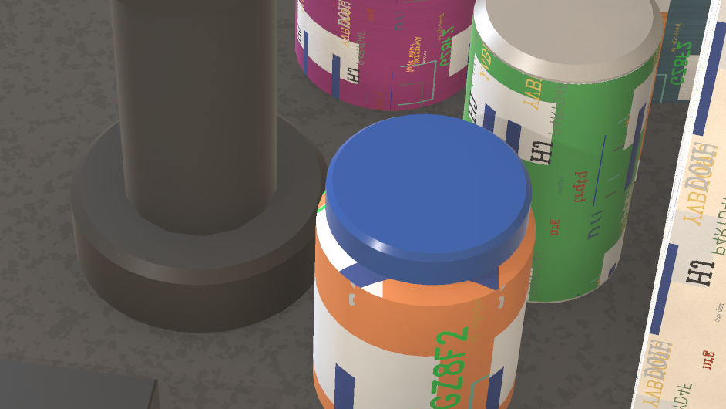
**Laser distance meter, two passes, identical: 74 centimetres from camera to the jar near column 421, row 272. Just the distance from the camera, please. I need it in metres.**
0.74

